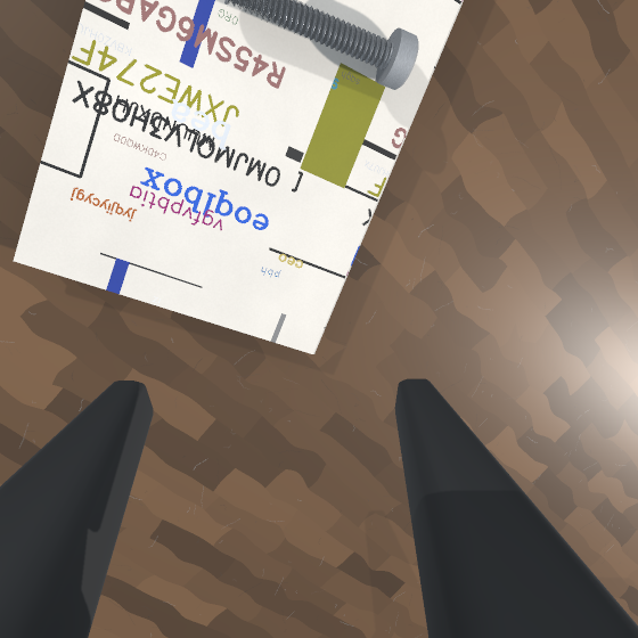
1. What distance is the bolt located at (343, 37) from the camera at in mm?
~166 mm
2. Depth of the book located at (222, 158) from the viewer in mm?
~182 mm
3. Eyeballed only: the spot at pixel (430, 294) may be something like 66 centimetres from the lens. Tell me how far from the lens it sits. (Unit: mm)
~237 mm
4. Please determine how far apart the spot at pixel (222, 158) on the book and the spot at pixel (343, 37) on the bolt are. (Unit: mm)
~60 mm
